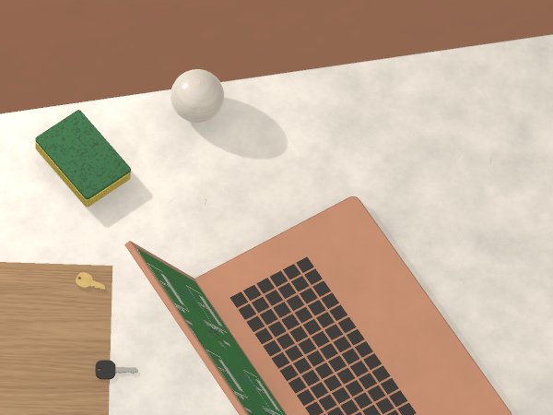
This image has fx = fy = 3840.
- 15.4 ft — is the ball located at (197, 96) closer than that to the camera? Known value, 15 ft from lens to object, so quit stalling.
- Yes
